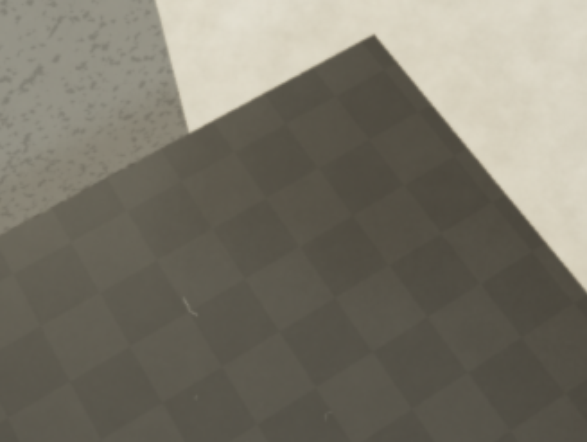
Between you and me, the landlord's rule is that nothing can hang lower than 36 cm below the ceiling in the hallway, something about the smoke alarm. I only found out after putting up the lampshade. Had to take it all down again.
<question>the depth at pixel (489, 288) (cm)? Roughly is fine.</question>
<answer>~25 cm</answer>
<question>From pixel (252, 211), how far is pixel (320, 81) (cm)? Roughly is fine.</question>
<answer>~6 cm</answer>
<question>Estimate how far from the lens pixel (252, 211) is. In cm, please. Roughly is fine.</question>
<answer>~26 cm</answer>
